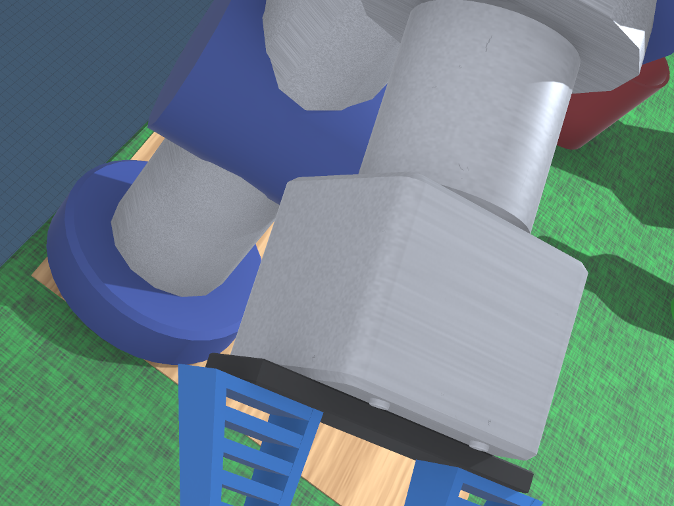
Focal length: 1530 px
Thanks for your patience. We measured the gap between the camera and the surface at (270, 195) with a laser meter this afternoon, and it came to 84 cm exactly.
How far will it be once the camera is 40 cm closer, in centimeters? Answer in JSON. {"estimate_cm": 44}
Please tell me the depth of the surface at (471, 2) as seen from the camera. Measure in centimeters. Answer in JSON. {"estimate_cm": 39}
